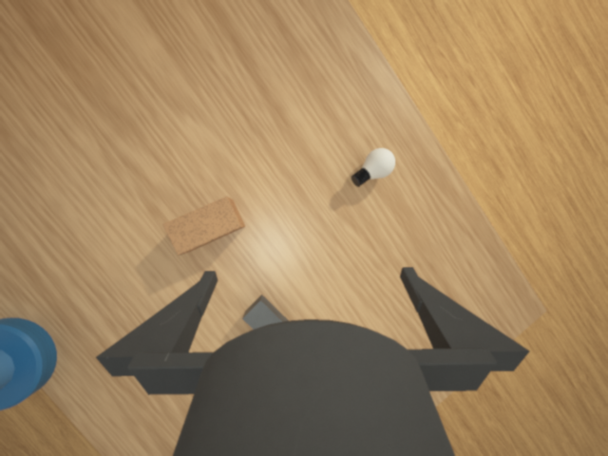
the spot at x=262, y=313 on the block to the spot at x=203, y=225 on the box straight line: 12 centimetres
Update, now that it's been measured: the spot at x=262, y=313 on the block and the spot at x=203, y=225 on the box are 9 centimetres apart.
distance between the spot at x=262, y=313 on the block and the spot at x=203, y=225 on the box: 9 centimetres
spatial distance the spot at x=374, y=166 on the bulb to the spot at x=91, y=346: 30 centimetres
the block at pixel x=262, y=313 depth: 21 centimetres
